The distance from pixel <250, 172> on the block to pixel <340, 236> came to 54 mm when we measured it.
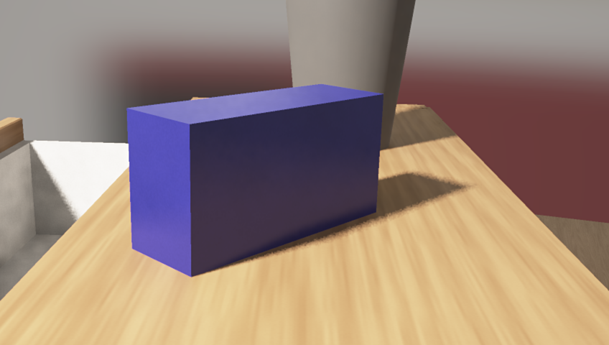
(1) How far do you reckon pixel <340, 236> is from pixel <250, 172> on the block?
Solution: 54 mm
